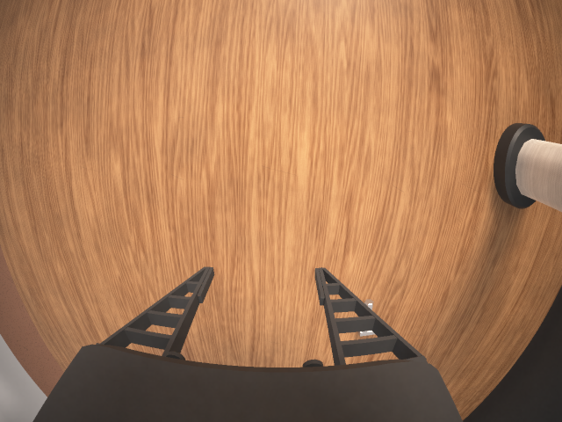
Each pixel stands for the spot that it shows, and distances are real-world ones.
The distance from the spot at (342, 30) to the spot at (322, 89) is 54 mm.
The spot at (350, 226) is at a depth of 206 mm.
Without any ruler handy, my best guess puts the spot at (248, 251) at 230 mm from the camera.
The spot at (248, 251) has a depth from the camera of 214 mm.
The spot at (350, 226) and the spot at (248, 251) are 89 mm apart.
